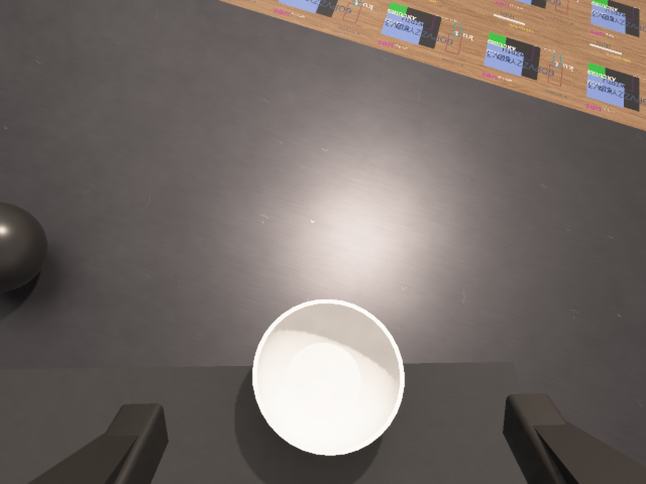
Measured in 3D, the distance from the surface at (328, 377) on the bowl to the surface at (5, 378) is 234 millimeters.
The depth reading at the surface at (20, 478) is 339 millimeters.
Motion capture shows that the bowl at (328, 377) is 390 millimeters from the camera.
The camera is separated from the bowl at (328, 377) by 390 millimeters.
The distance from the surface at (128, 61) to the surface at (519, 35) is 1477 millimeters.
